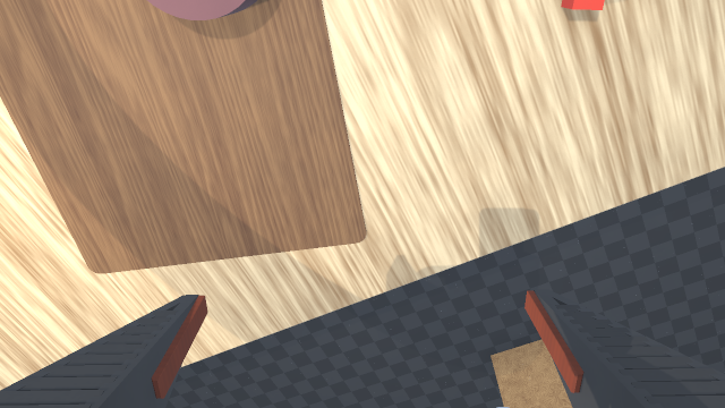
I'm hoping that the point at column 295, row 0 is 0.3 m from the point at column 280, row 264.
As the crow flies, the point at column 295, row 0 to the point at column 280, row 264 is 0.27 m.
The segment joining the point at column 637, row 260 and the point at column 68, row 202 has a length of 1.44 m.
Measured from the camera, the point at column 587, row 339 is 0.09 m away.
